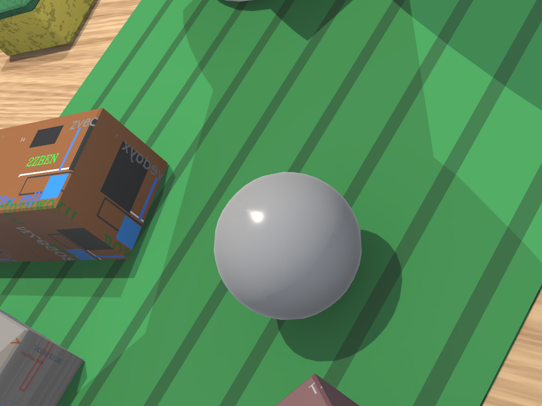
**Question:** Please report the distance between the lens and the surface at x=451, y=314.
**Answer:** 8.5 in.

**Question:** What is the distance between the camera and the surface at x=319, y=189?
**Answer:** 8.8 in.

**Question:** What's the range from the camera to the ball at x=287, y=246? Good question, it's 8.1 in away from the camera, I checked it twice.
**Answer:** 8.1 in.

